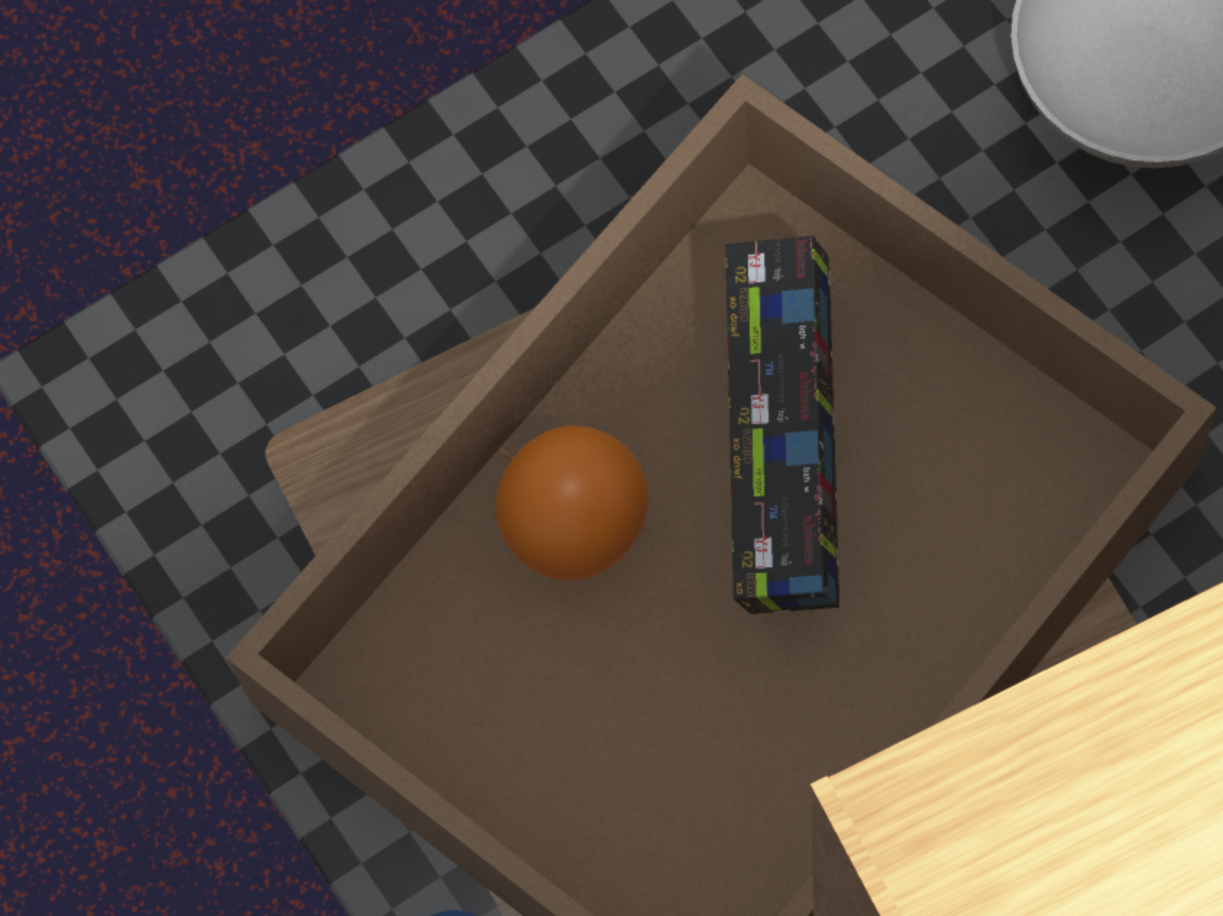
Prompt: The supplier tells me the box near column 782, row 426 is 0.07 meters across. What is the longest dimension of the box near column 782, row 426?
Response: 0.26 meters

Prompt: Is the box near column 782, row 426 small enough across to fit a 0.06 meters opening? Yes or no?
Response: no

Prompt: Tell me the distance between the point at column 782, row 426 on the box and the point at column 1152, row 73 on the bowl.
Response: 0.42 meters

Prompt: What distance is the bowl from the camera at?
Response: 2.45 meters

